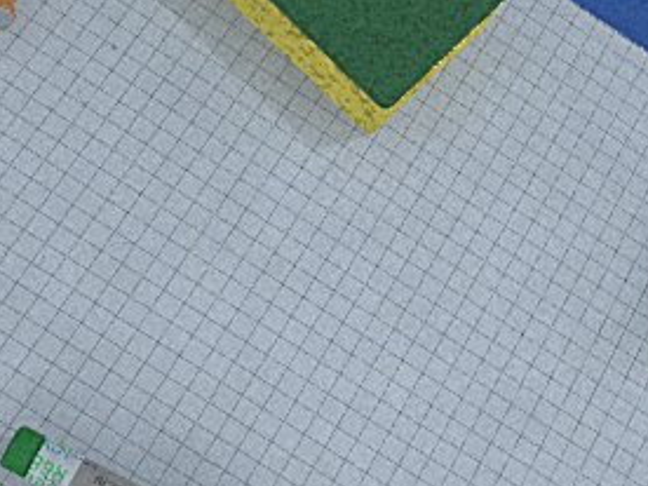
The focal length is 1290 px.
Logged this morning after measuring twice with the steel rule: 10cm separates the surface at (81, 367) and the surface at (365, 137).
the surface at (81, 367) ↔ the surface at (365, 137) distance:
10cm
